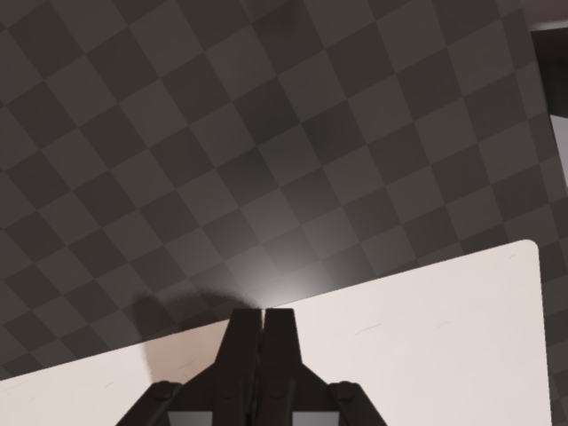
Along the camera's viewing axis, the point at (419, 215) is 202 millimeters out.
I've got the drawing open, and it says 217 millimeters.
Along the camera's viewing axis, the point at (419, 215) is 217 millimeters out.
